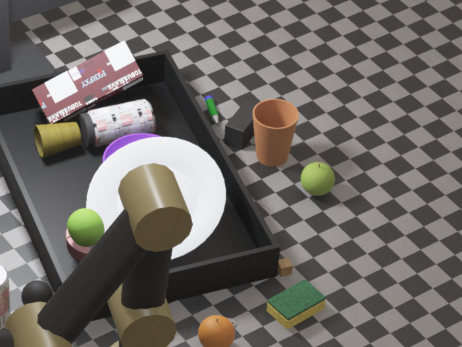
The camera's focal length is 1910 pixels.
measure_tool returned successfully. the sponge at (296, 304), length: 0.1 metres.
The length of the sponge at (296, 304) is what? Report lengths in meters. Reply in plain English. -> The overall length of the sponge at (296, 304) works out to 0.1 metres.
